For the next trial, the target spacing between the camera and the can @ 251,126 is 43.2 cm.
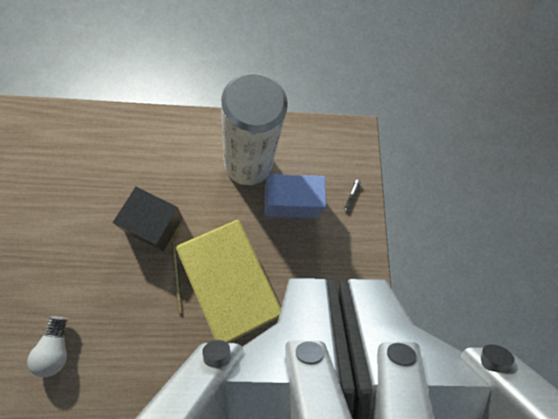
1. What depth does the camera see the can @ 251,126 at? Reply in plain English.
The depth of the can @ 251,126 is 29.4 cm.
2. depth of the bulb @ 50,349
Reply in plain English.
In camera coordinates, the bulb @ 50,349 has a depth of 33.2 cm.
